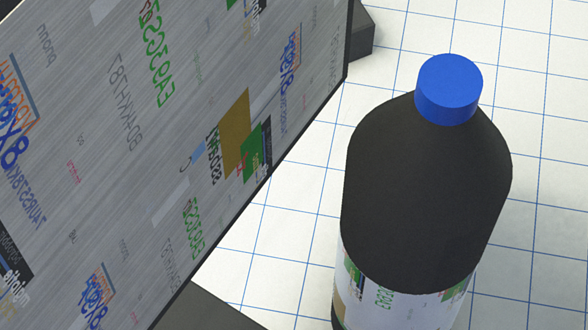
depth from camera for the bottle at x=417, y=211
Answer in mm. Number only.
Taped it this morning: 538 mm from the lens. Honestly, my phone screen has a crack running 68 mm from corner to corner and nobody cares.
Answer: 538
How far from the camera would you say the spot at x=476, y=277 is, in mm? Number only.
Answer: 815
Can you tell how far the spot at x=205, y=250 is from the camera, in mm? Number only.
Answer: 682
